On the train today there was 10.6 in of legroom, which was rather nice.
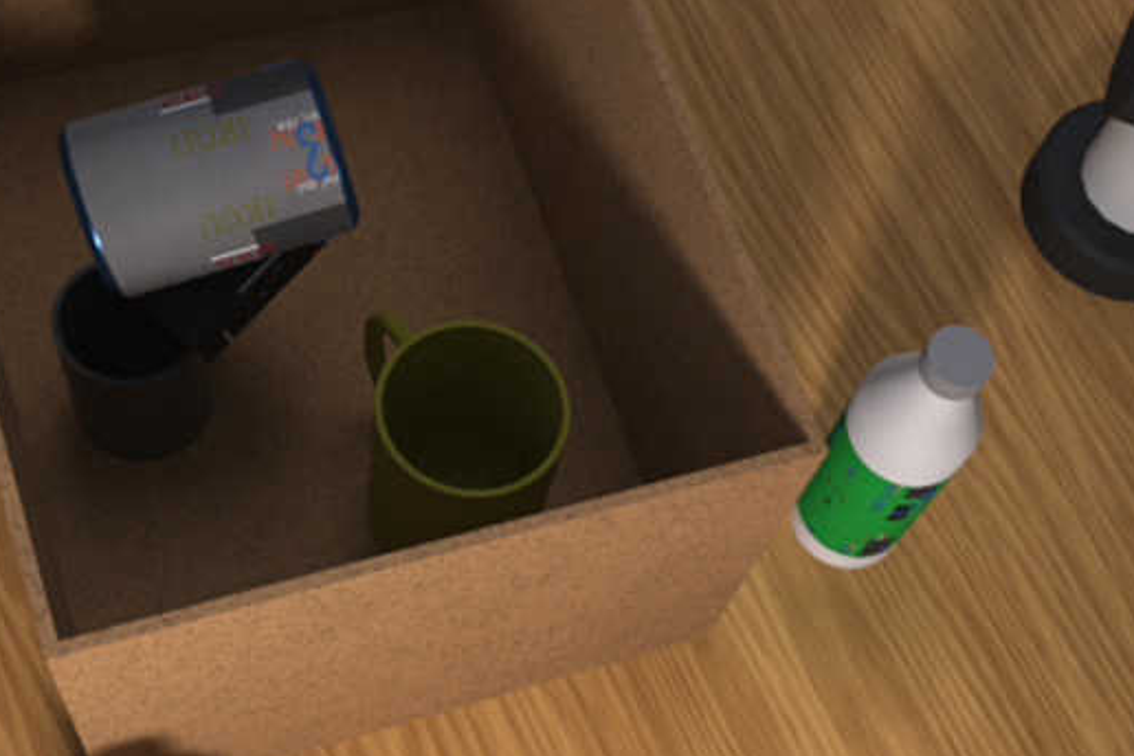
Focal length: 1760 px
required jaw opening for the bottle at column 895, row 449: 2.2 in
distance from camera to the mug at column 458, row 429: 35 in
